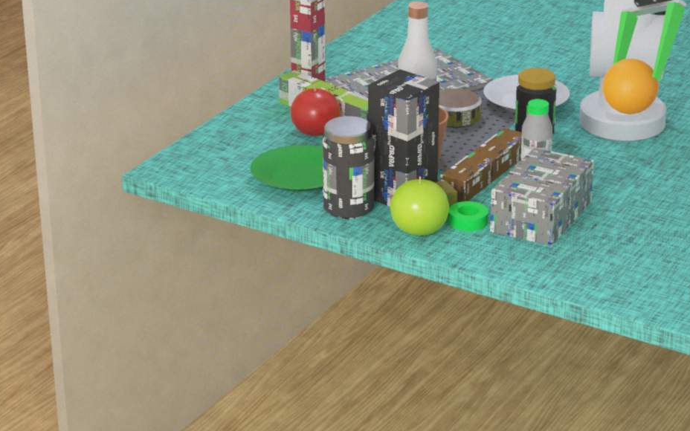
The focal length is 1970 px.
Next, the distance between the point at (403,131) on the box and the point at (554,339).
1.19m or so.

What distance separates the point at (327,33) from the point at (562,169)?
Looks like 0.99m.

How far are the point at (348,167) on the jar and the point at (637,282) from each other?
The distance is about 0.45m.

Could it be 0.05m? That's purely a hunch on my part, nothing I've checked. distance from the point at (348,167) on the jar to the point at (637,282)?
Looks like 0.45m.

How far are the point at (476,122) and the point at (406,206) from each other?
Around 0.42m, point to point.

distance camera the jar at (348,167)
2.85m.

